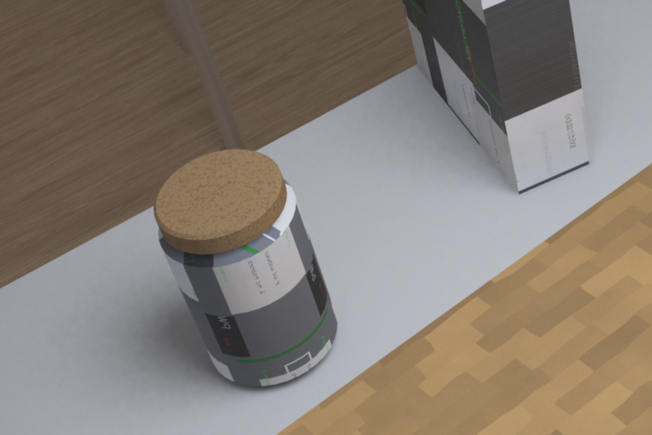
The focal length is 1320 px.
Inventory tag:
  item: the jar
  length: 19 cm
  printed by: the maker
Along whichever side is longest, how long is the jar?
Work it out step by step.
True size ≈ 19.0 cm (given)
Answer: 19.0 cm
